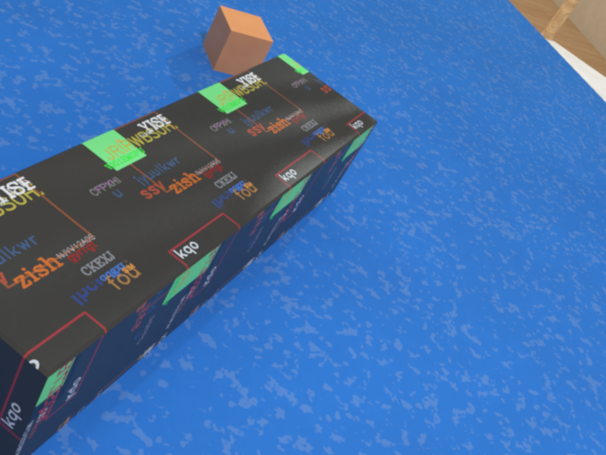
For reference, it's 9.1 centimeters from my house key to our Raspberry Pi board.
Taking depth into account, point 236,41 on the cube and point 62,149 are 12 centimeters apart.
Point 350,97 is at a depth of 42.5 centimeters.
